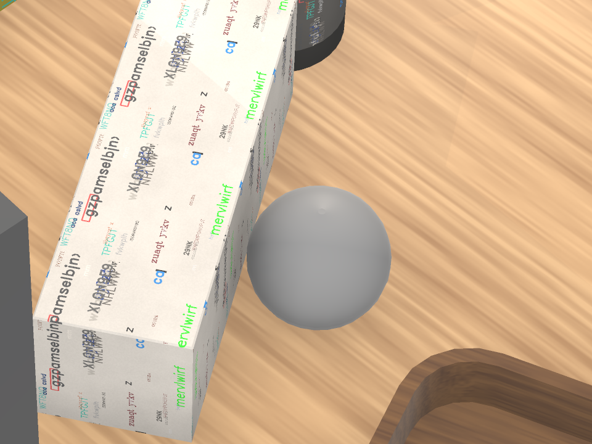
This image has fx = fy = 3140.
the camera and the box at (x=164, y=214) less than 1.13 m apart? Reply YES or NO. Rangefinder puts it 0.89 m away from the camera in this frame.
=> YES
